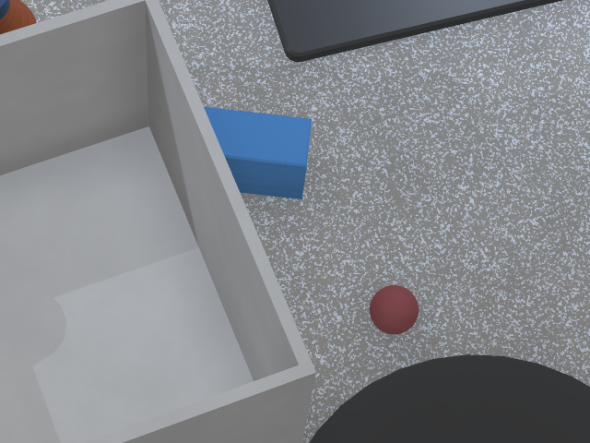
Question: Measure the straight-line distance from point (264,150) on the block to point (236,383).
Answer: 15 centimeters

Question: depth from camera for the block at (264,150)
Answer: 125.5 centimeters

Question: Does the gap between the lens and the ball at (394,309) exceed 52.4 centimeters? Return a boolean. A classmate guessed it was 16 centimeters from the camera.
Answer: true

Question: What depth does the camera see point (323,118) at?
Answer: 132.6 centimeters

